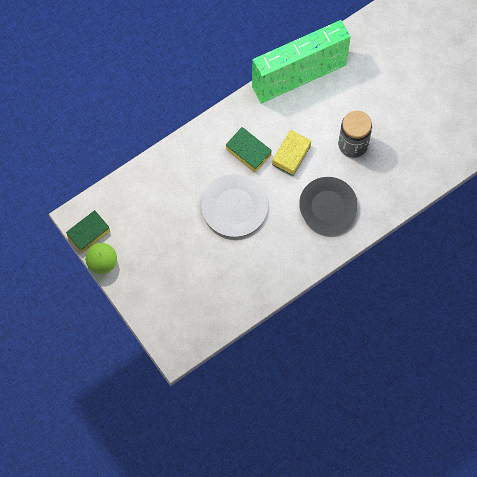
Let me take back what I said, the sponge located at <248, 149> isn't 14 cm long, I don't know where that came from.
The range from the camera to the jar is 411 cm.
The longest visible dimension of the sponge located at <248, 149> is 11 cm.
